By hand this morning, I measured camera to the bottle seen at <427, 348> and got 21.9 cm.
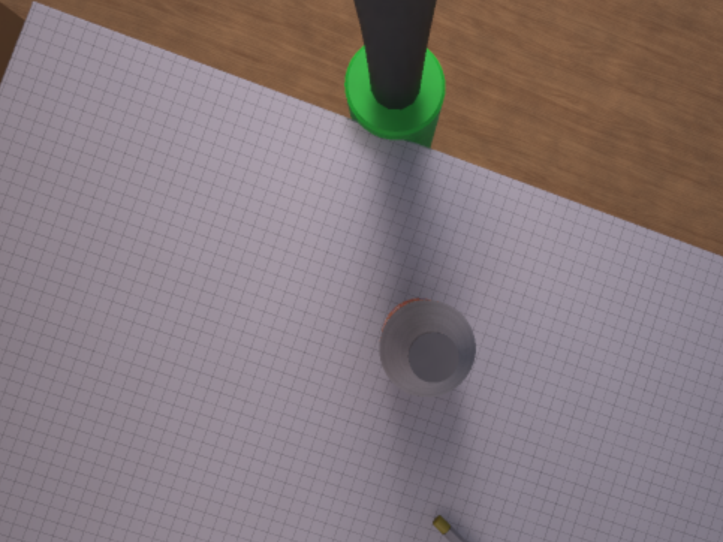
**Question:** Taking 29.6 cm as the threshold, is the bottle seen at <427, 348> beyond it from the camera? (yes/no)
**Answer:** no

